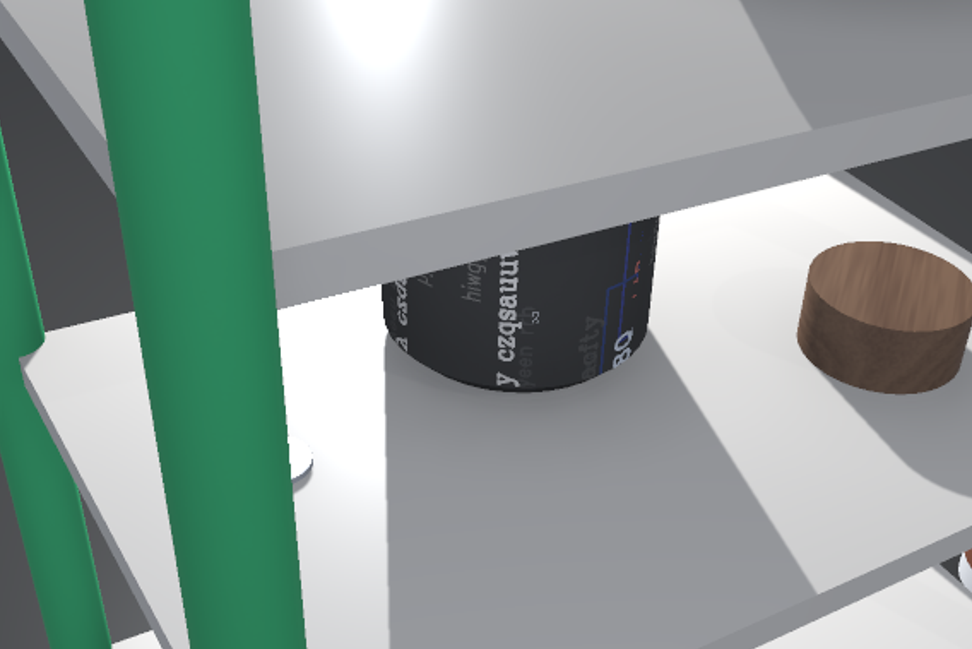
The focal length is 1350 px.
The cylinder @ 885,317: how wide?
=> Approx. 52 millimetres
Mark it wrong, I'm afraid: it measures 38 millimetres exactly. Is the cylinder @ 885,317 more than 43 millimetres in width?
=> Nope
